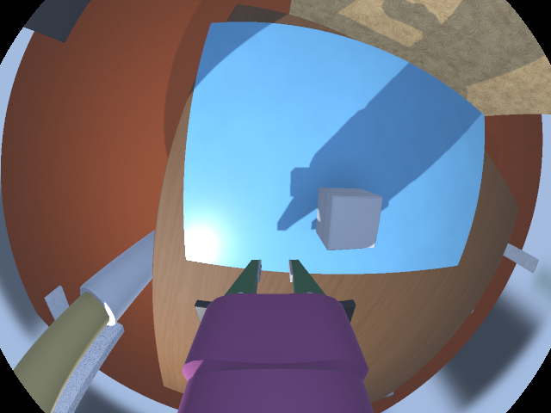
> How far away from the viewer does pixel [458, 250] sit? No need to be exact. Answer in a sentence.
The depth of pixel [458, 250] is 8 in.
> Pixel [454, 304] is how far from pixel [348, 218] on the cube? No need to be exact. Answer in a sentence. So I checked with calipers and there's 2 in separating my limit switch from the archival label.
The segment joining pixel [348, 218] on the cube and pixel [454, 304] has a length of 16 in.
